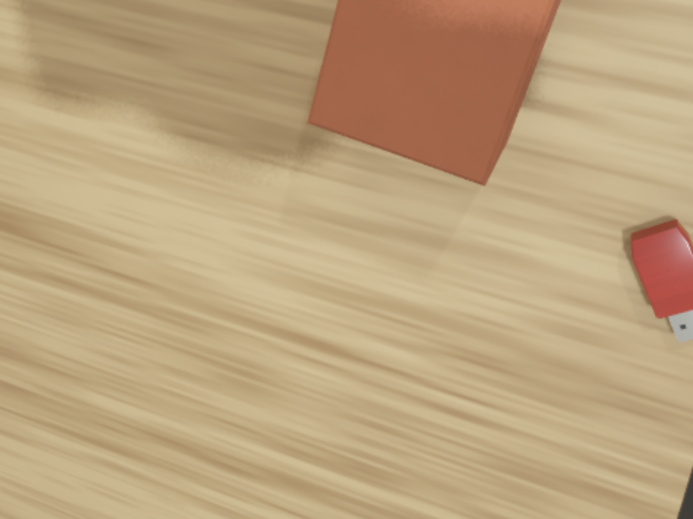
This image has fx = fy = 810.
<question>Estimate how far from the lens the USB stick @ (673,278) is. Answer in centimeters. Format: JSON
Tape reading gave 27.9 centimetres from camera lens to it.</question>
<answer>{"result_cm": 27.9}</answer>
